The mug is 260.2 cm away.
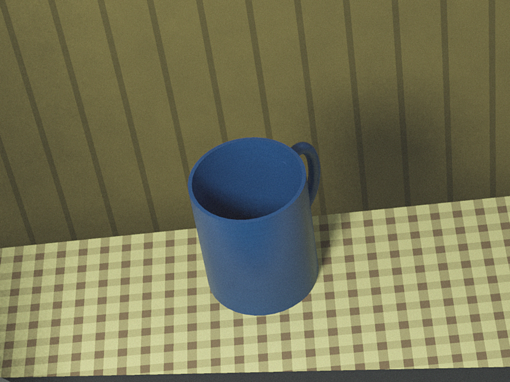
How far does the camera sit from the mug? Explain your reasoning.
Depth ≈ 260.2 cm (given)
There's nothing to calculate: the depth is 260.2 cm.
